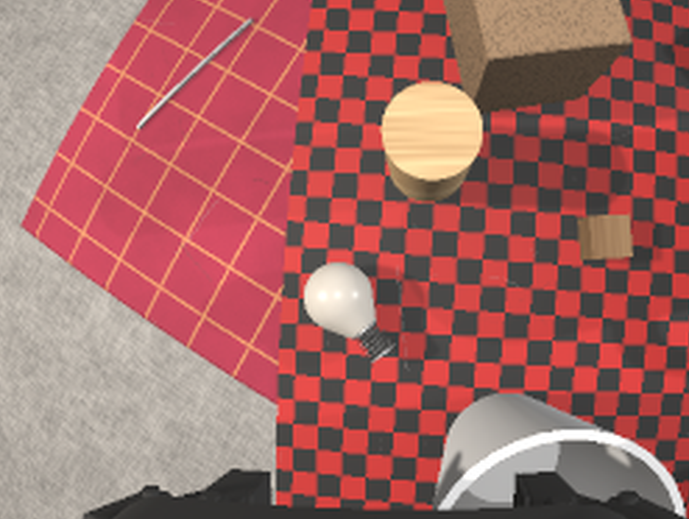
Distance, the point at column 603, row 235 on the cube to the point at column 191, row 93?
21 cm
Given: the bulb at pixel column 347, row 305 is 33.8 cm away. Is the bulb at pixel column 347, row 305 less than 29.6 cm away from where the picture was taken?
nope
